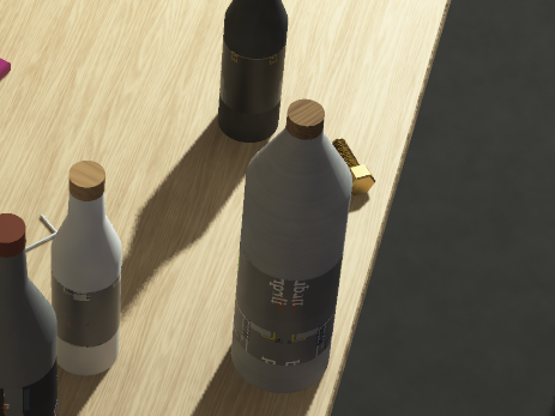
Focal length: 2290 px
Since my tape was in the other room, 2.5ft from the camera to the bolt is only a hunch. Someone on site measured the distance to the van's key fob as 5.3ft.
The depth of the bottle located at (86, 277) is 6.3ft.
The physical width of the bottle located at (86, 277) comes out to 0.2ft.
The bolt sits 7.1ft from the camera.
